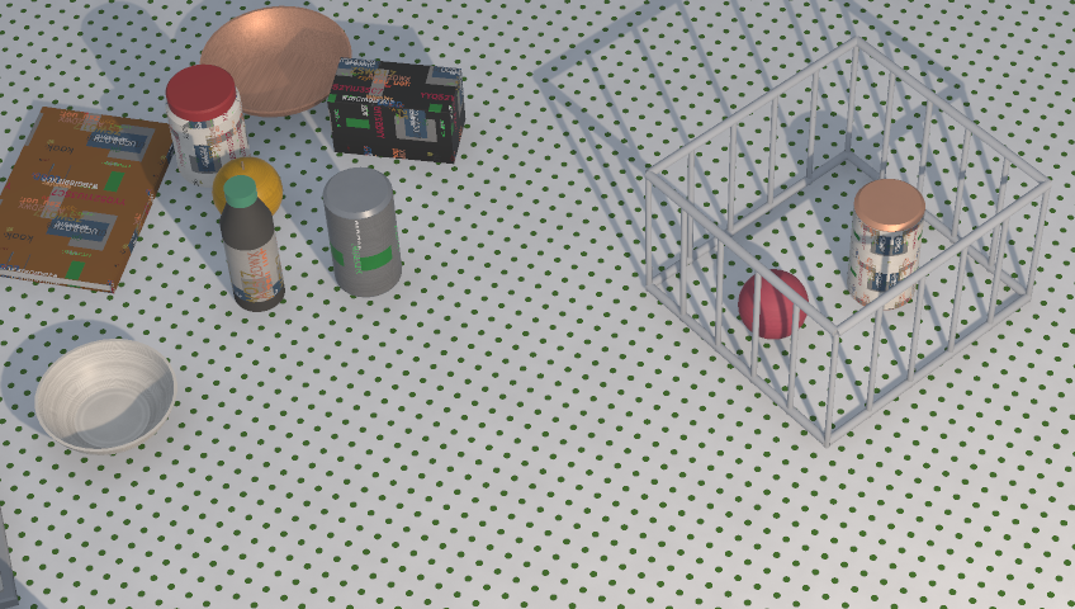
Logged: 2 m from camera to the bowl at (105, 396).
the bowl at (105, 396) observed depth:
2 m.
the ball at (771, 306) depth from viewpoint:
1.98 m.
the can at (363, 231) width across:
0.05 m.
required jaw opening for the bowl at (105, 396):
0.11 m.
